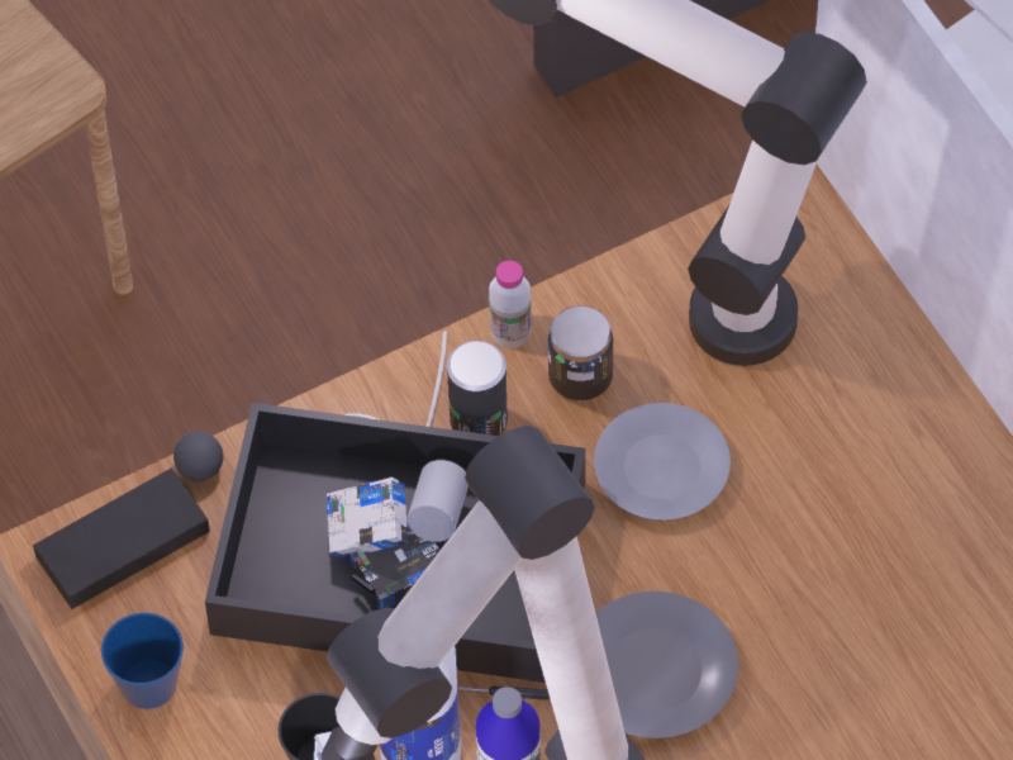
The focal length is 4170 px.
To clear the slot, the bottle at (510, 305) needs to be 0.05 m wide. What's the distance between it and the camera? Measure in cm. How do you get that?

Physical span ≈ 4.5 cm
Edges: (490, 305), (530, 303)
Span in pixels = √((530 − 490)² + (305 − 303)²) = 40 px
Depth = focal length × physical span ÷ span in pixels = 4170 × 4.5 ÷ 40 = 469.1 cm
